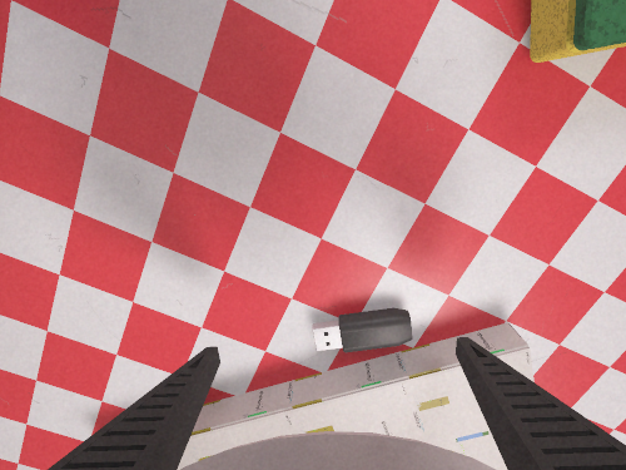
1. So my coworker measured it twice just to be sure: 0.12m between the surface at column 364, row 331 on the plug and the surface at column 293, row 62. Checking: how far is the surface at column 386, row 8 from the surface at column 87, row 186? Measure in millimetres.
142 mm
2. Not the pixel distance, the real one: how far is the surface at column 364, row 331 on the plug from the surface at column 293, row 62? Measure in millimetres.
The answer is 120 mm.
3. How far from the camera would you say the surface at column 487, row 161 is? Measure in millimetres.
It's 138 mm away.
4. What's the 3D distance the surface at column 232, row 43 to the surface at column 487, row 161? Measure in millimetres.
I get 113 mm.
